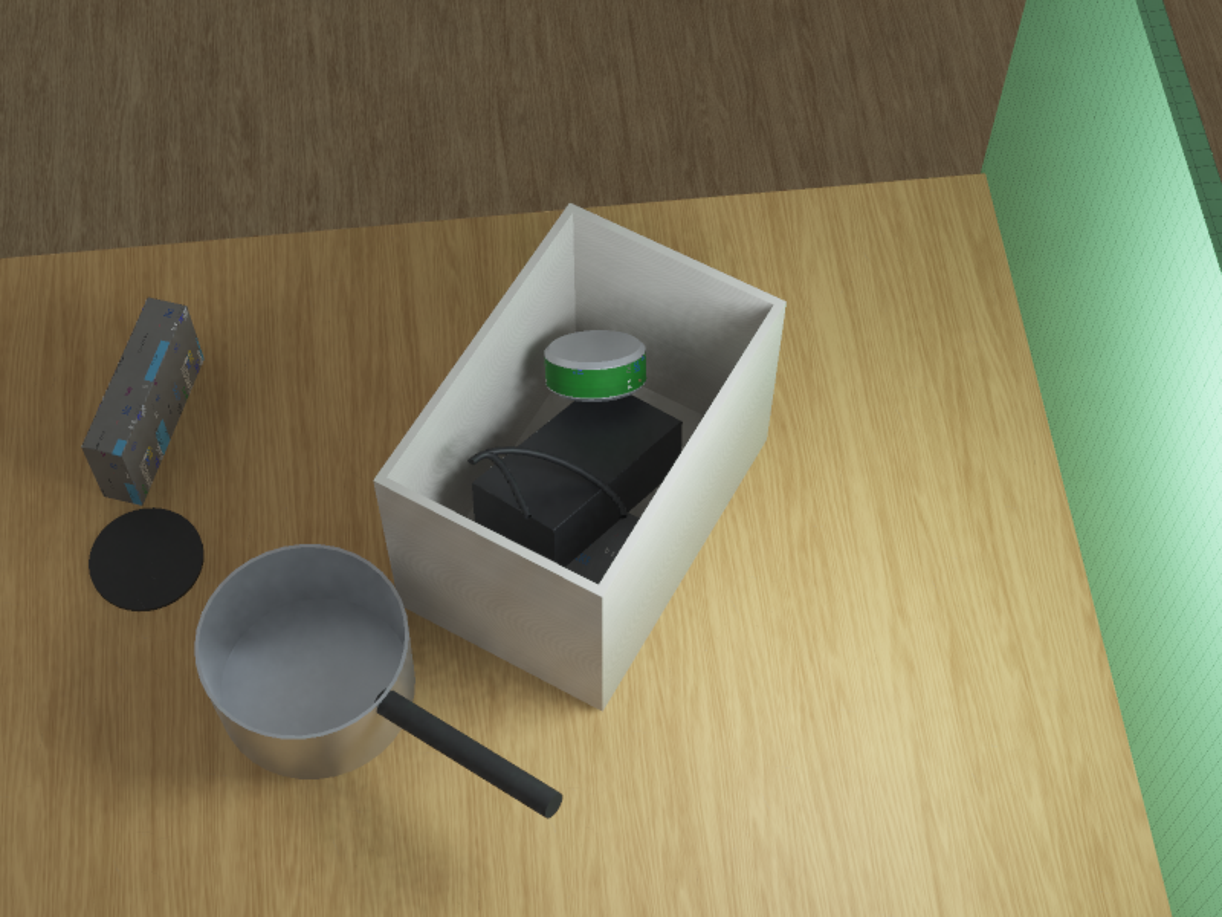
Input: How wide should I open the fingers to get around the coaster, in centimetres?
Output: 10 cm
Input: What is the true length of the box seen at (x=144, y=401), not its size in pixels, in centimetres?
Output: 18 cm
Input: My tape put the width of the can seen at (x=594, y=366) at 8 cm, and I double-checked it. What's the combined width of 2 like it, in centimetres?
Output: 16 cm
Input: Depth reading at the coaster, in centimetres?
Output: 168 cm
